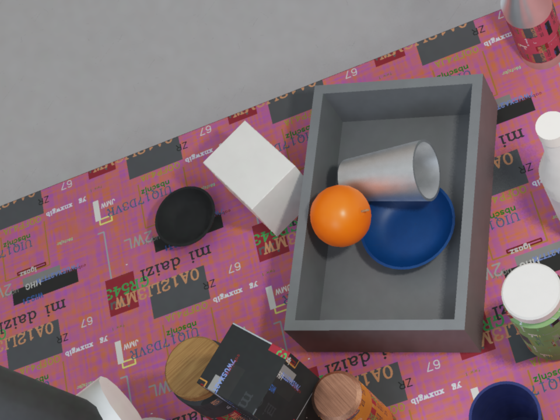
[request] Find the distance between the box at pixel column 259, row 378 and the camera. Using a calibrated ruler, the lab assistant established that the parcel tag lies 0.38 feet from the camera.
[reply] Looks like 4.2 feet.
